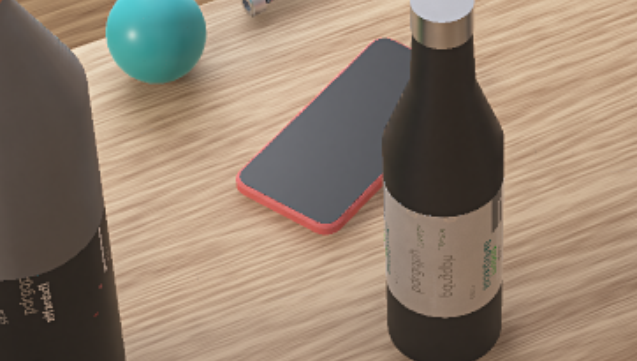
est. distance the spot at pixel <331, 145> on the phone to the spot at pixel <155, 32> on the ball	0.1m
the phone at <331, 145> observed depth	1.6m
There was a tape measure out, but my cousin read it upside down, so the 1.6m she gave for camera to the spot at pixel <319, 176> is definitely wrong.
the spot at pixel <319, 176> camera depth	1.5m
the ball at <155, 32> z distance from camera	1.6m
